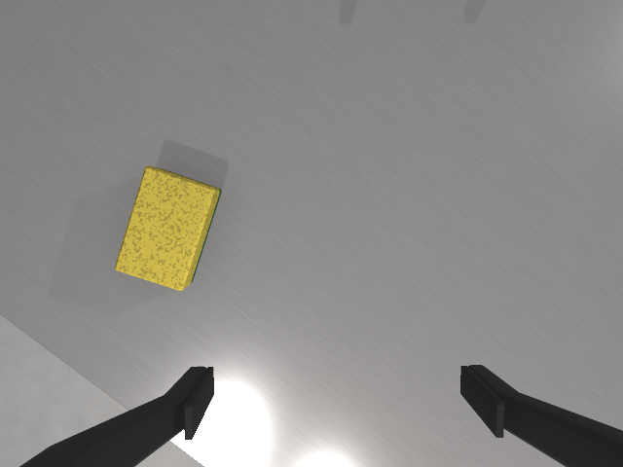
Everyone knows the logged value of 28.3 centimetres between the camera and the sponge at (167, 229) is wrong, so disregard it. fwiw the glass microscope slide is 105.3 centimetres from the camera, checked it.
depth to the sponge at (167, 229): 33.6 centimetres
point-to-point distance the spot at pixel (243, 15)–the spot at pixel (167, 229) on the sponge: 19.8 centimetres
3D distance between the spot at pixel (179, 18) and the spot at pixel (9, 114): 17.2 centimetres
